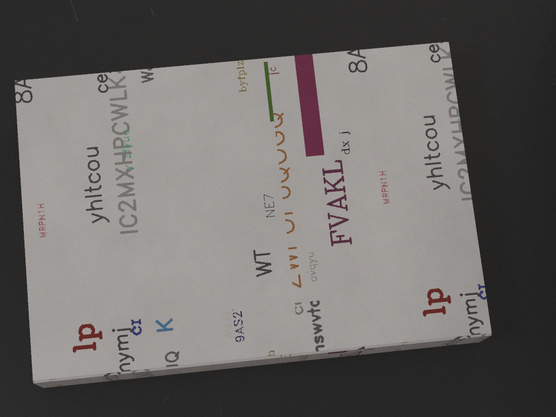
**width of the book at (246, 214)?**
14.6 cm

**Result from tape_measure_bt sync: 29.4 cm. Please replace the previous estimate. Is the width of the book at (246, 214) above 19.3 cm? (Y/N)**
Y

